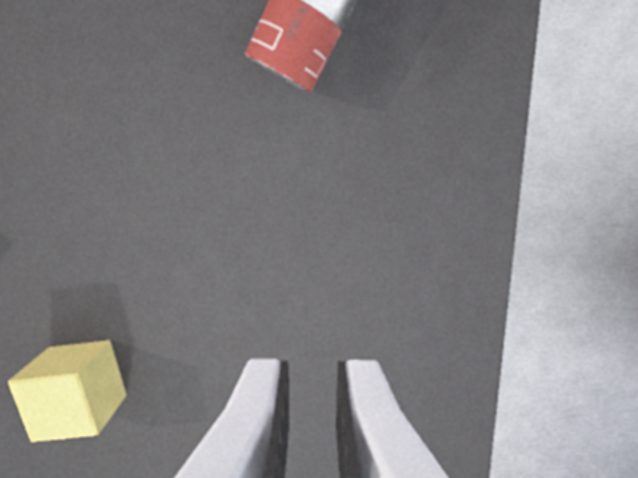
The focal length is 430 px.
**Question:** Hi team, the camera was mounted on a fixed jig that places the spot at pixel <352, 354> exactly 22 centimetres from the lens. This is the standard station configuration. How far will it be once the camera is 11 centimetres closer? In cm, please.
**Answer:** 11 centimetres

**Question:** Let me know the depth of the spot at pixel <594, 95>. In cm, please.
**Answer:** 99.3 centimetres

